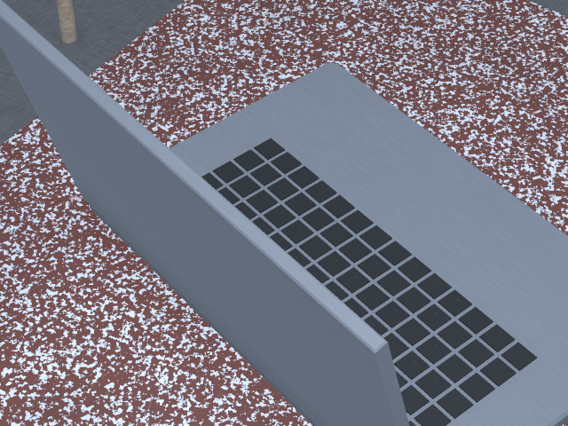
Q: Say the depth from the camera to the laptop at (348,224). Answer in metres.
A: 0.93 metres.
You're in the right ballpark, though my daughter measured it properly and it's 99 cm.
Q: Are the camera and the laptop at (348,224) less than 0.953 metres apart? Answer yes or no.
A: No.
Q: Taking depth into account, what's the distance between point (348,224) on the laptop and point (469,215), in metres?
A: 0.091 metres.
